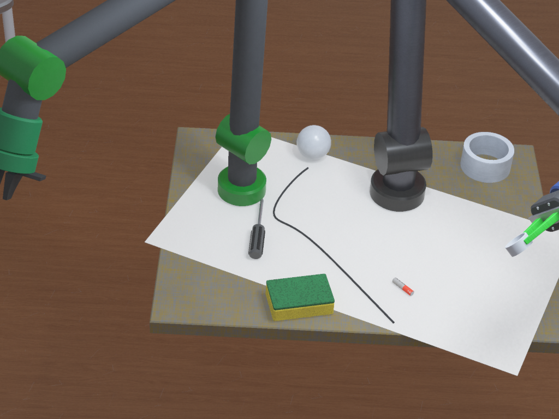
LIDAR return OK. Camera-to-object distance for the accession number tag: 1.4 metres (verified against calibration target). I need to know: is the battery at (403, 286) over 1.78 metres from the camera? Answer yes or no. yes
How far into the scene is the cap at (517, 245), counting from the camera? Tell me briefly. The cap at (517, 245) is at a depth of 1.82 metres.
